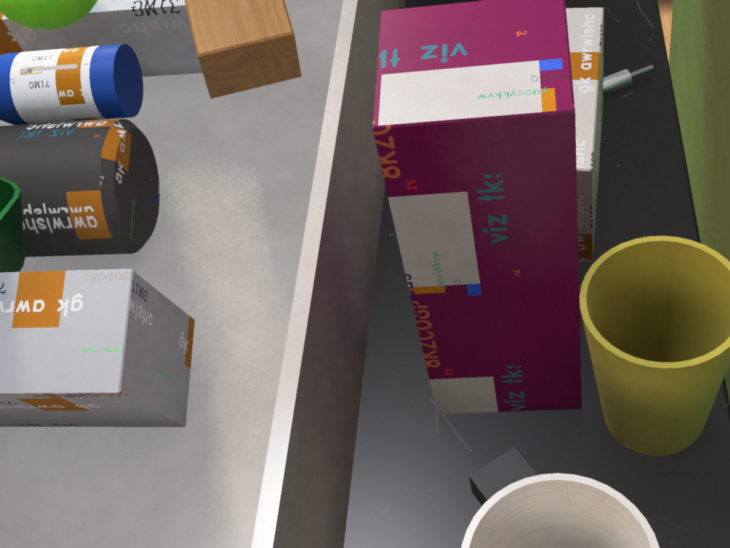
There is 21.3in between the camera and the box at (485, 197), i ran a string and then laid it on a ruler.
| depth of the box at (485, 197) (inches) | 21.3 |
